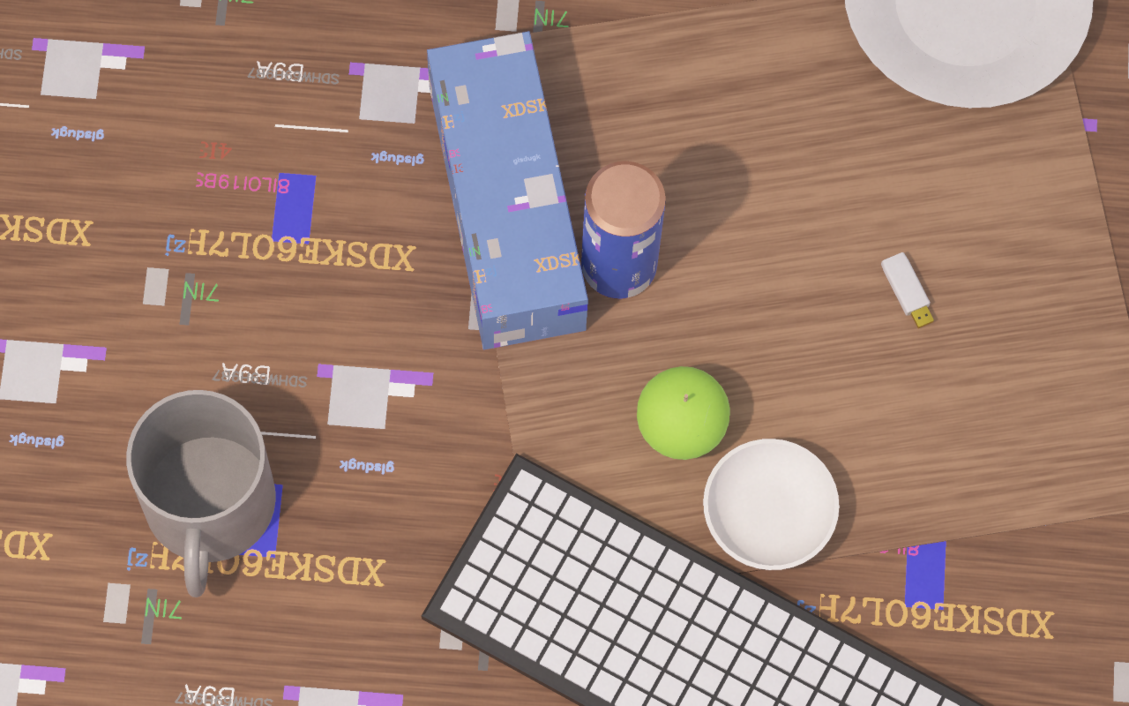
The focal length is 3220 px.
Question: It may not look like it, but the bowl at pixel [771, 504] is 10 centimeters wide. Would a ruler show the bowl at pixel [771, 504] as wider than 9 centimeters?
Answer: yes

